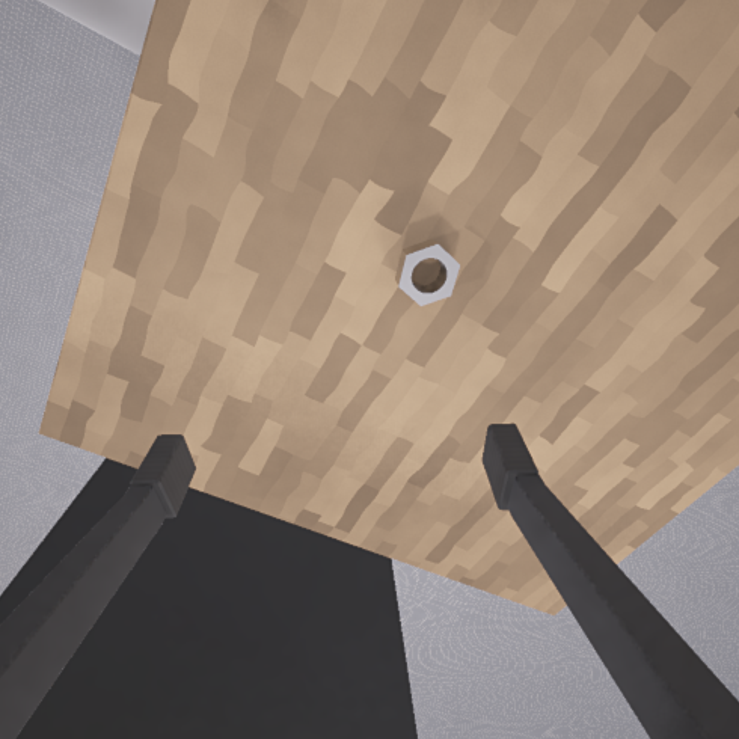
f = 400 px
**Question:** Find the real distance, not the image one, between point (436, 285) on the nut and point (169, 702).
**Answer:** 19.9 inches

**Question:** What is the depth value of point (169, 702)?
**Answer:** 16.6 inches

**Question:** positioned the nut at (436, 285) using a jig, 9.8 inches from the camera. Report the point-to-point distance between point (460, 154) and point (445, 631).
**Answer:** 93.3 inches

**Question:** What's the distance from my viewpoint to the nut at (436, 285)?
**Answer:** 9.8 inches

